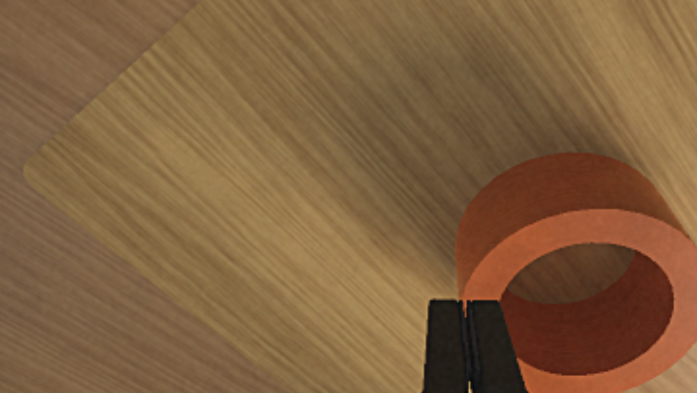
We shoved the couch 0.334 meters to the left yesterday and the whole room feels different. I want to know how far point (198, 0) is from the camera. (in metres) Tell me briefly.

Roughly 0.244 meters from the viewpoint.

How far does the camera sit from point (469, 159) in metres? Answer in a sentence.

I'd estimate 0.267 meters.

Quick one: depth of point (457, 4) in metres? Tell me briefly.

Depth: 0.23 meters.

